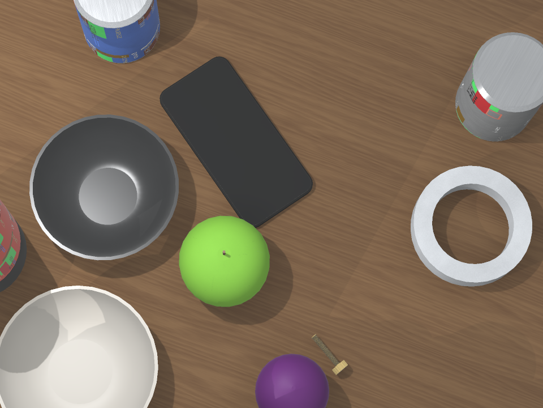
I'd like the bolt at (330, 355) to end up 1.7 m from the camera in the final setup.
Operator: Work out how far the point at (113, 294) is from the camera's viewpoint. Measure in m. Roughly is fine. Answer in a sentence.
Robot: The distance between the lens and the point at (113, 294) is 1.3 m.
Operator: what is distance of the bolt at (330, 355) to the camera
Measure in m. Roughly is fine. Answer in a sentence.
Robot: The bolt at (330, 355) is at a depth of 1.3 m.
